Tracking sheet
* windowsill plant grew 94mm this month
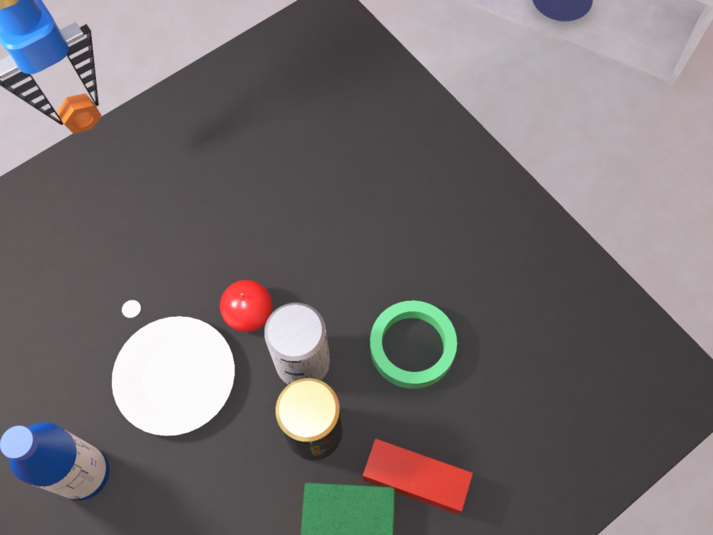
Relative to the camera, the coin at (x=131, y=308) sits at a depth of 976mm.
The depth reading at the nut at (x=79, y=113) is 872mm.
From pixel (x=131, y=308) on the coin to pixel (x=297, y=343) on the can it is 264mm.
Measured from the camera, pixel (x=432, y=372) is 917mm away.
